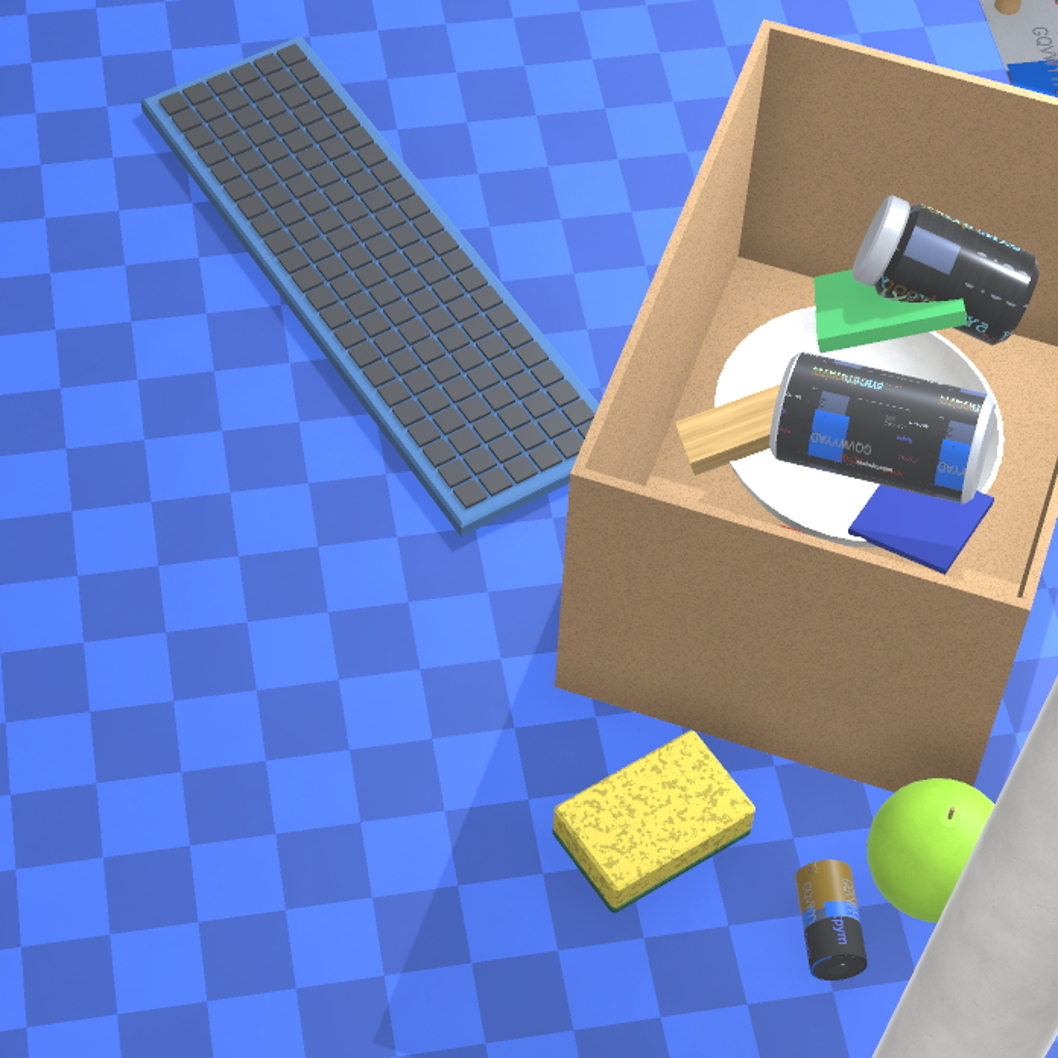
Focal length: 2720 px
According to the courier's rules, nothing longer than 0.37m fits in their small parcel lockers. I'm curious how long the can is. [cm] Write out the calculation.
Distance ~ 157.8 cm
Edges: (775, 402), (986, 451)
Span in pixels = sqrt((986 - 775)**2 + (451 - 402)**2) = 217 px
Physical span = distance * span in pixels / focal length = 157.8 * 217 / 2720 = 12.6 cm
